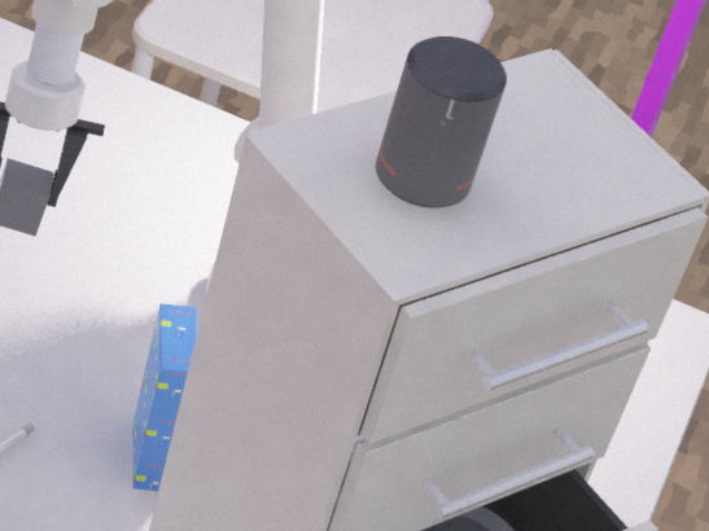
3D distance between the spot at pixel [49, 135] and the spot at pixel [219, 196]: 0.7 feet
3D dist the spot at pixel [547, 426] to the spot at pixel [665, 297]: 0.5 feet
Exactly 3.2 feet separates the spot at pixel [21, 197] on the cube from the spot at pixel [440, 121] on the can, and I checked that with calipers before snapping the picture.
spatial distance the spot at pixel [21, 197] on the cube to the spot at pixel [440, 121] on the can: 3.2 feet
